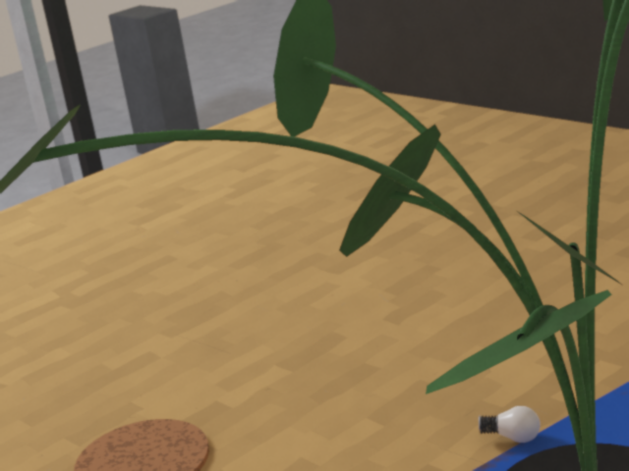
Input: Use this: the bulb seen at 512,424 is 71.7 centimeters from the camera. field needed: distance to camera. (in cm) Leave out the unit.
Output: 71.7
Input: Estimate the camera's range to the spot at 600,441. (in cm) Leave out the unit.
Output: 71.7
